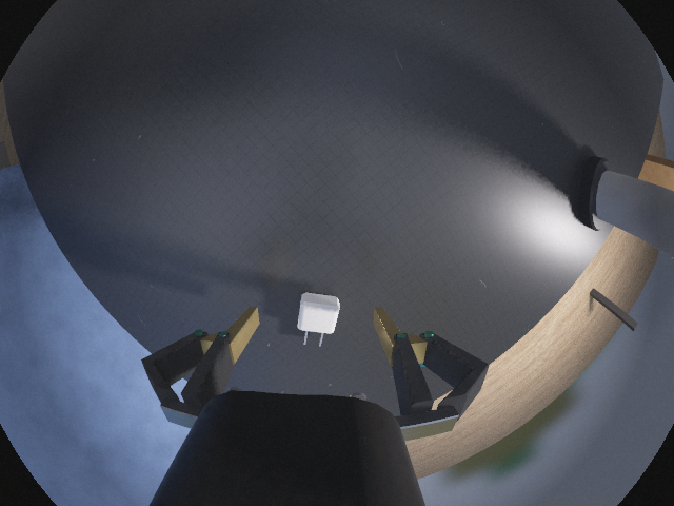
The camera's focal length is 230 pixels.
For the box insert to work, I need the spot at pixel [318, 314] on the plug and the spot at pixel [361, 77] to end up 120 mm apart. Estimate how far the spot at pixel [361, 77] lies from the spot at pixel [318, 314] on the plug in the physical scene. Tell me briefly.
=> roughly 164 mm
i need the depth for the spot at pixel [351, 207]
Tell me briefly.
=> About 153 mm.
